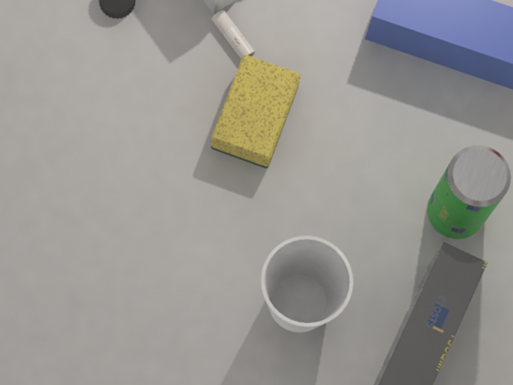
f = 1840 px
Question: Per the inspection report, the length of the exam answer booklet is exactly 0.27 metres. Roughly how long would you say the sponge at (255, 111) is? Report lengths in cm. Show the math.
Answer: Depth ≈ 165.4 cm
Edge pixels: (238, 158), (272, 64)
Span in the image = √((272 - 238)² + (158 - 64)²) = 100 px
Actual span = depth × span in the image / focal length = 165.4 × 100 / 1840 = 9.0 cm
